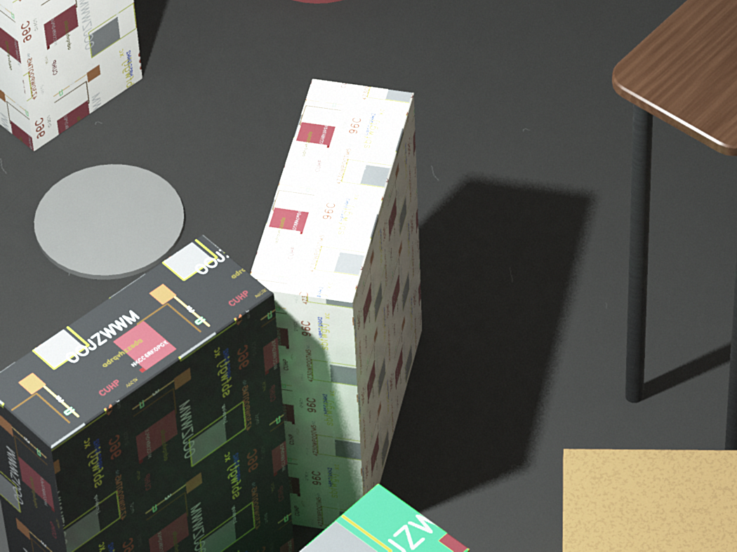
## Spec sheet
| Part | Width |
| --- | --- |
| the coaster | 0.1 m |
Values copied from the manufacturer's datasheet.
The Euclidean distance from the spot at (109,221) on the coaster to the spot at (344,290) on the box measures 0.4 m.
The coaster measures 0.1 m across.
